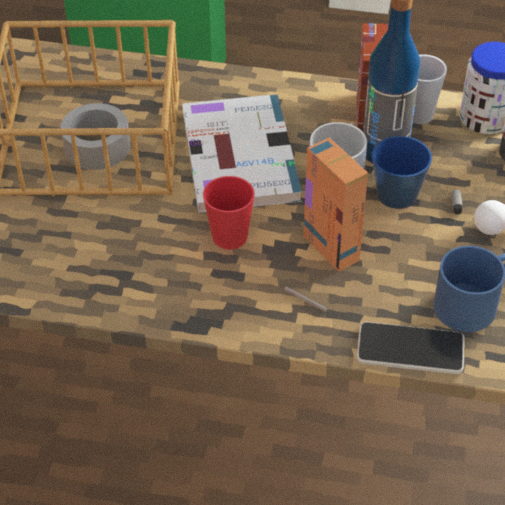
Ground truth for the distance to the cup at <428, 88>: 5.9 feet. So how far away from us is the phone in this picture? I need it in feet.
5 feet from the camera.
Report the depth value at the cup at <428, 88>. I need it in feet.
5.9 feet, going by the figure you gave.
